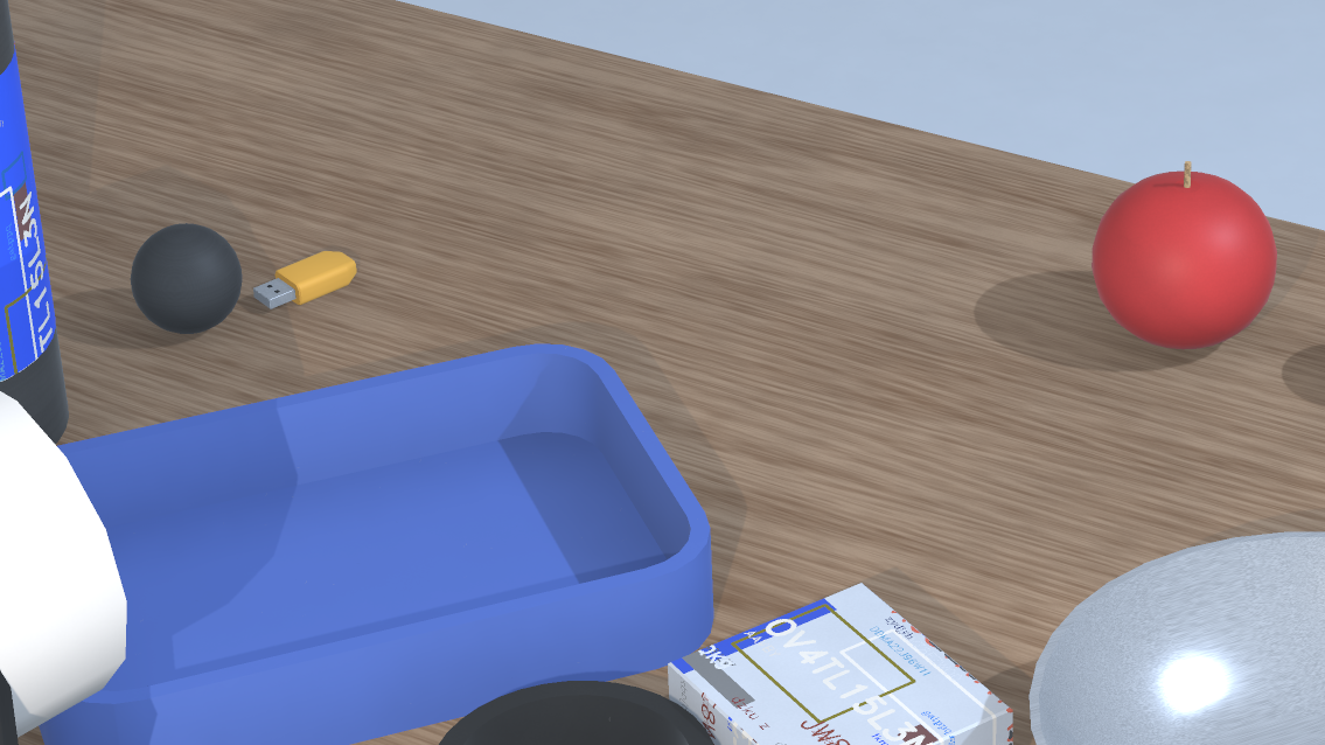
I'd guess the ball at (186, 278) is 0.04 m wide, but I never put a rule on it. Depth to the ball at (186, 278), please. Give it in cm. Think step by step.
Real span ≈ 4.2 cm
Edge pixels: (147, 239), (225, 317)
Apparent span = sqrt((225 - 147)^2 + (317 - 239)^2) = 110 px
Focal length ≈ 3640 px
Depth = focal length * real span / apparent span = 3640 * 4.2 / 110 = 139.0 cm
